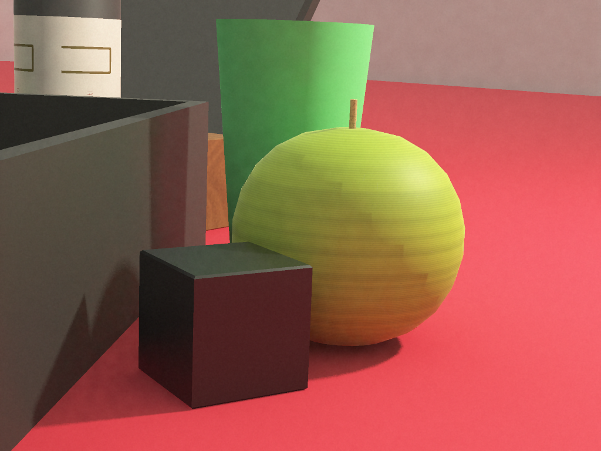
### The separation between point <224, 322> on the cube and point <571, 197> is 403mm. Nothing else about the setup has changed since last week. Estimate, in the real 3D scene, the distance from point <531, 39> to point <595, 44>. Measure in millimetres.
Straight-line distance, point <531, 39> to point <595, 44>: 160mm.

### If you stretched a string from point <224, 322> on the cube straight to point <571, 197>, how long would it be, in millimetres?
The straight-line distance between point <224, 322> on the cube and point <571, 197> is 403mm.

